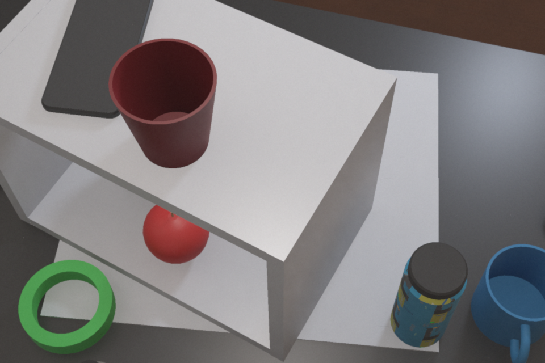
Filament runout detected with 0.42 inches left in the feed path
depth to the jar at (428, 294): 31.7 inches
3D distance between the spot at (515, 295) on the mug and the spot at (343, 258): 8 inches
